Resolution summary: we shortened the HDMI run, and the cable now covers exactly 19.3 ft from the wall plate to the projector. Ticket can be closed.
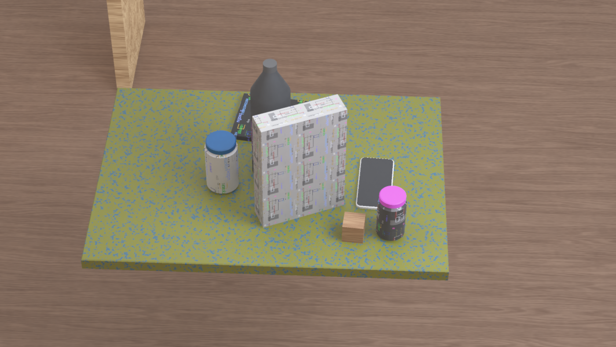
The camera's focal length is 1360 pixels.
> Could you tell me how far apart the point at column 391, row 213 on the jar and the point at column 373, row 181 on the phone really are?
0.7 ft
